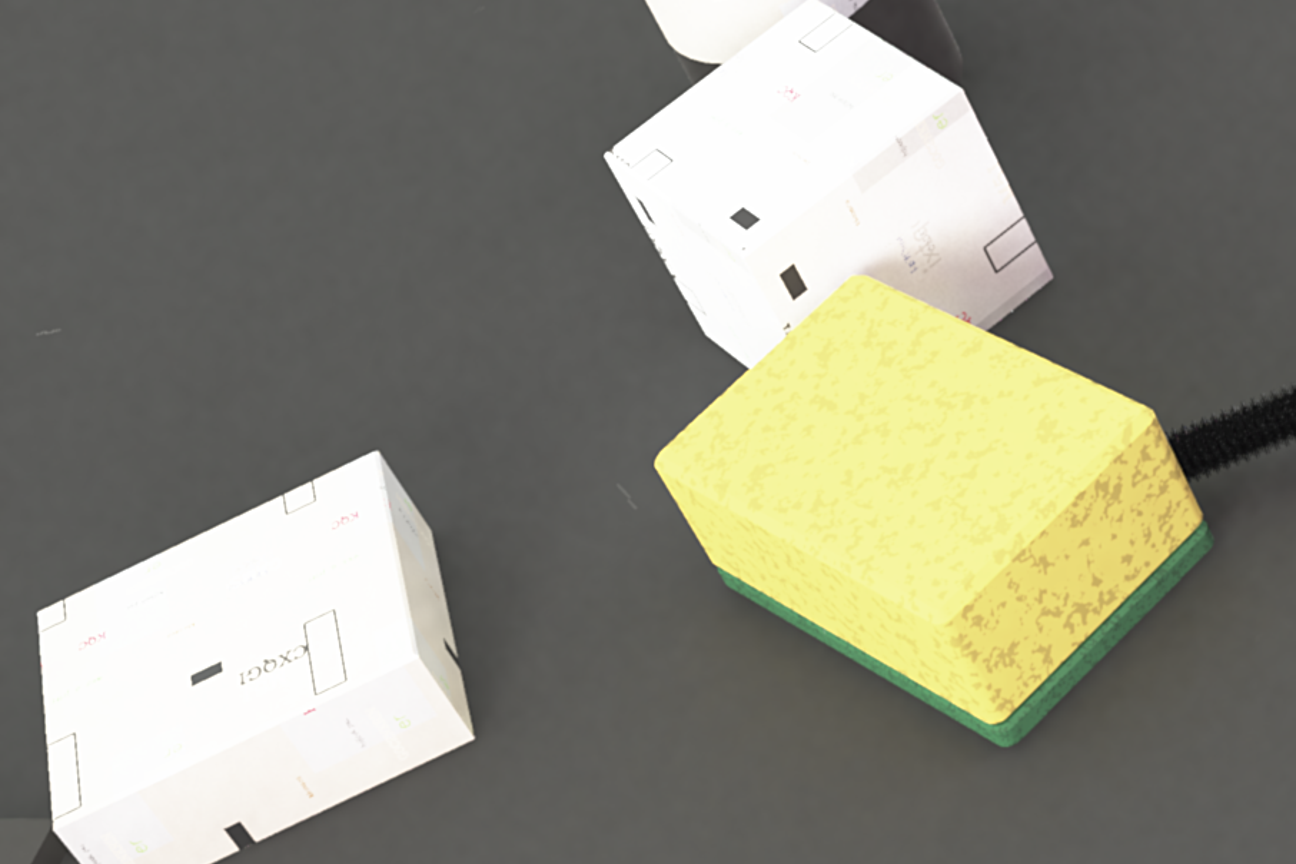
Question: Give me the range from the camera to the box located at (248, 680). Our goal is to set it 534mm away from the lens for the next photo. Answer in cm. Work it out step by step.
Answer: Real size ≈ 9.0 cm
Opposite edges: (51, 772), (442, 586)
Apparent size = √((442 - 51)² + (772 - 586)²) = 433 px
Focal length ≈ 3800 px
Distance = focal length · real size / apparent size = 3800 · 9.0 / 433 = 79.0 cm
